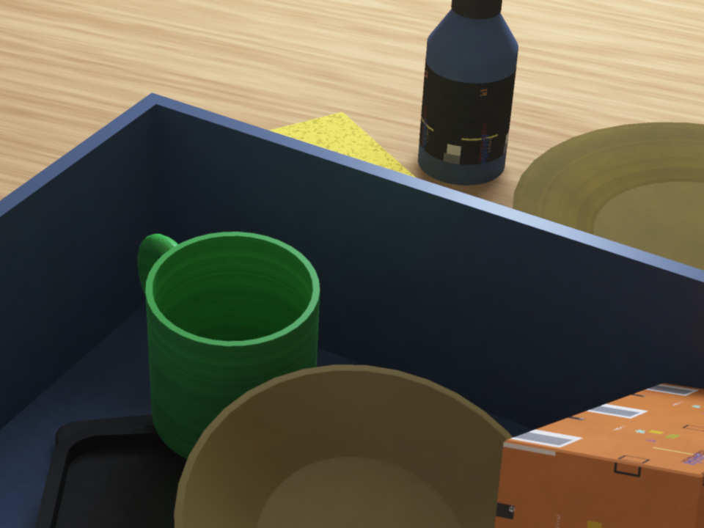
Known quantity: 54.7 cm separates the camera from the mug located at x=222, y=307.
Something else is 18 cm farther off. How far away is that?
Going by the figure you gave, it's 72.7 cm.
